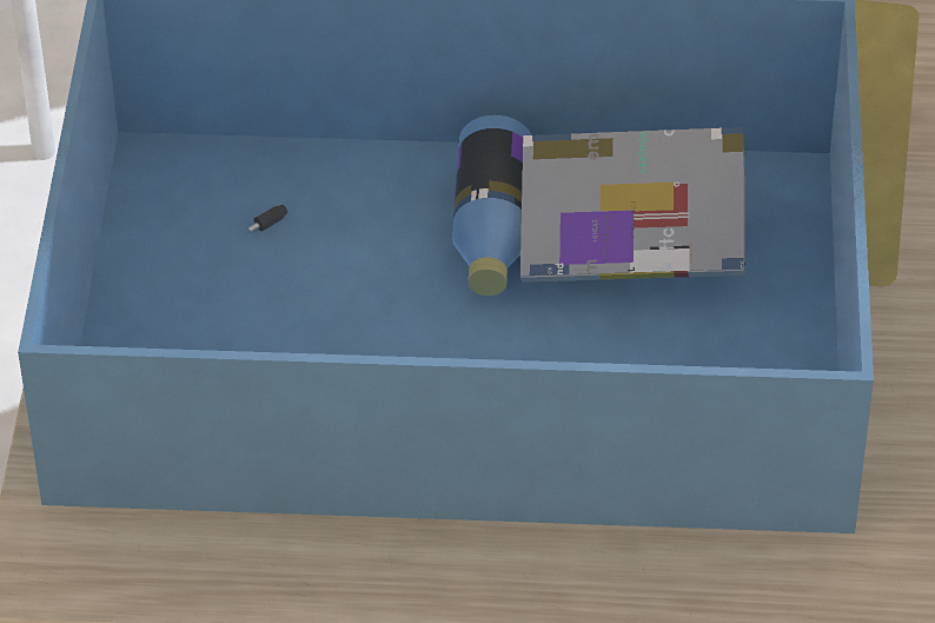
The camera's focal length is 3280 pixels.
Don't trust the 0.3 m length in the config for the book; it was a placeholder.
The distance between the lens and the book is 2.54 m.
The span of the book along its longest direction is 0.17 m.
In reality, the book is 0.12 m wide.
